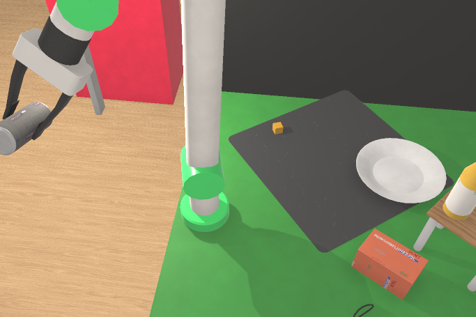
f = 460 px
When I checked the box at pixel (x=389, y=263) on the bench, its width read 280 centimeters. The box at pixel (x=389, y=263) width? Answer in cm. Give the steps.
280 centimeters can't be right, so I'll go by the picture.
Distance ≈ 92.5 cm
Edge pixels: (361, 245), (415, 280)
Span in the image = √((415 - 361)² + (280 - 245)²) = 64 px
Real span = distance × span in the image / focal length = 92.5 × 64 / 460 = 12.9 cm
